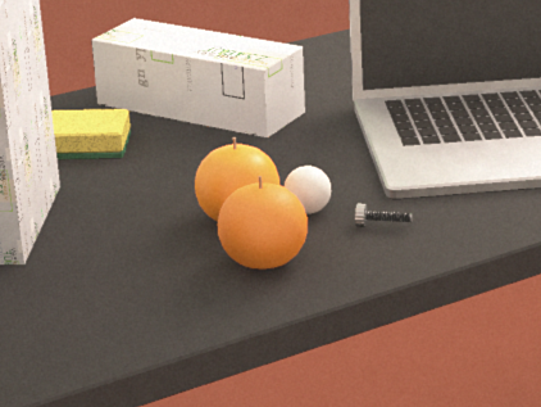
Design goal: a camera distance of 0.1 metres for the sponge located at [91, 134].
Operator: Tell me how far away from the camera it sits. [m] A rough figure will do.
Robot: 1.5
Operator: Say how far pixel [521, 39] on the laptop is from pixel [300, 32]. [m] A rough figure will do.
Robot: 2.6
